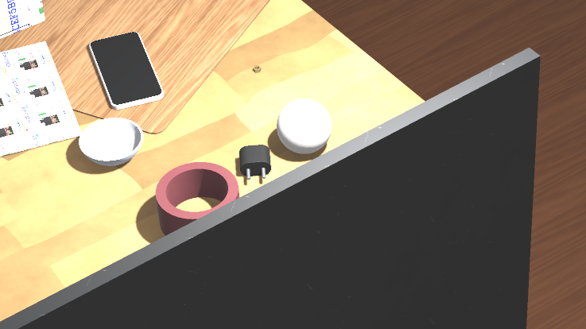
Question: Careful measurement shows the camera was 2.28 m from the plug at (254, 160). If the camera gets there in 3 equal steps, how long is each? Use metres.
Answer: Going by the figure you gave, it's 0.76 m.

